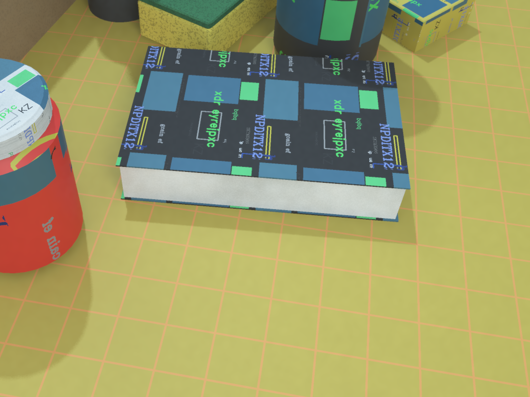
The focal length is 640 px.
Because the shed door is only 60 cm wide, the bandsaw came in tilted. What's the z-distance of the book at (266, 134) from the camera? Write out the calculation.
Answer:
Actual size ≈ 18.0 cm
Endpoints: (128, 120), (404, 143)
Size in the image = sqrt((404 - 128)^2 + (143 - 120)^2) = 277 px
Depth = focal length * actual size / size in the image = 640 * 18.0 / 277 = 41.6 cm
